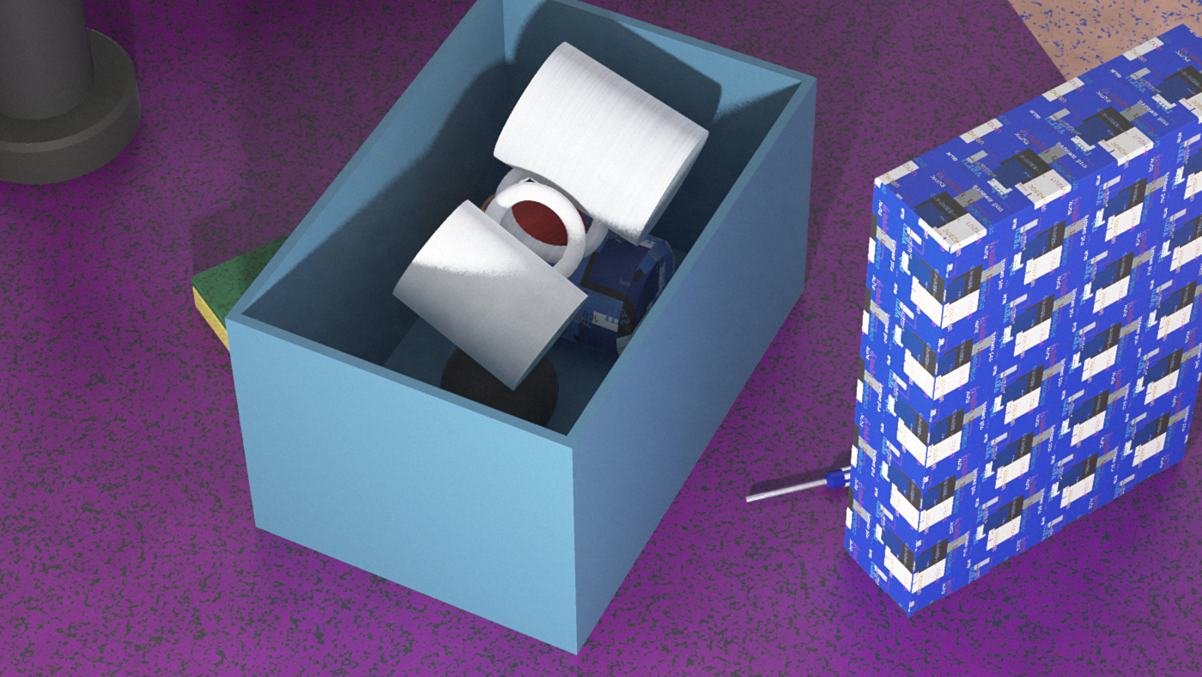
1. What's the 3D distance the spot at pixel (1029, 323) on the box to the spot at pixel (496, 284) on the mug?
Roughly 0.9 feet
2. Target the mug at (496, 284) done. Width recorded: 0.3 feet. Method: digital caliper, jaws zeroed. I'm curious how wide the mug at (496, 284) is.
0.3 feet
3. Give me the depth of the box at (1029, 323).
Roughly 5.1 feet
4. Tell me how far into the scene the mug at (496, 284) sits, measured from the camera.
Roughly 5.5 feet
